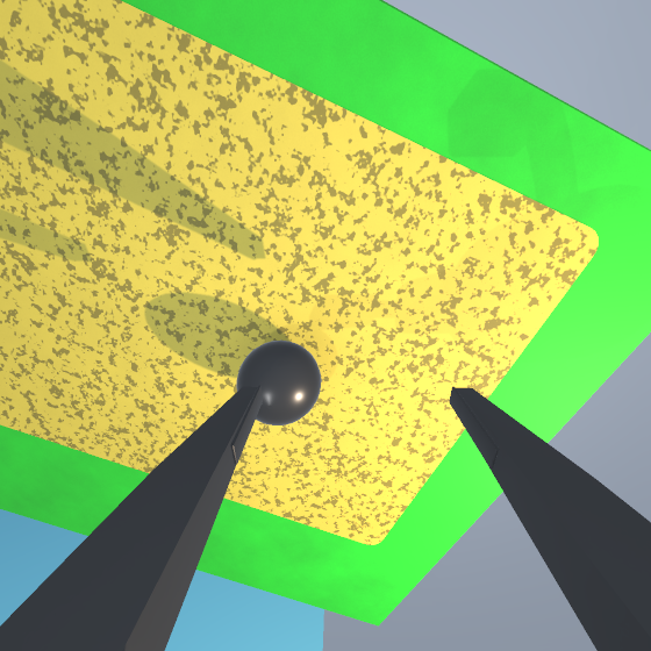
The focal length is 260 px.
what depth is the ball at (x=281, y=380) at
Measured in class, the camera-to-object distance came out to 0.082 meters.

0.082 meters

